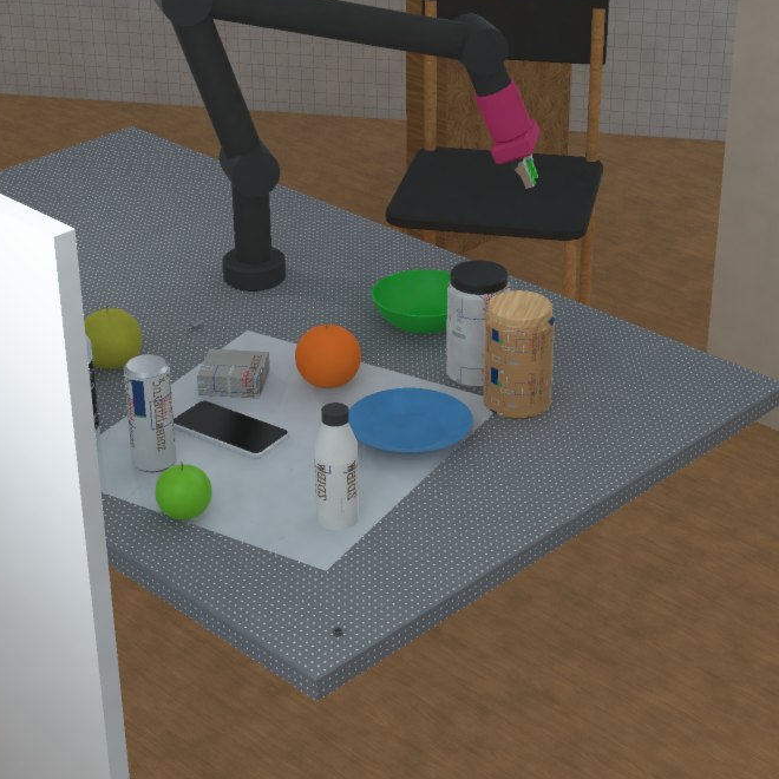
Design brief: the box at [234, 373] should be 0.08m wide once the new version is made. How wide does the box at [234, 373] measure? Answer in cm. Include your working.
Depth ≈ 224.4 cm
Endpoints: (200, 371), (267, 375)
Span in pixels = sqrt((267 - 200)^2 + (375 - 371)^2) = 67 px
Focal length ≈ 1770 px
Actual span = depth * span in pixels / focal length = 224.4 * 67 / 1770 = 8.5 cm
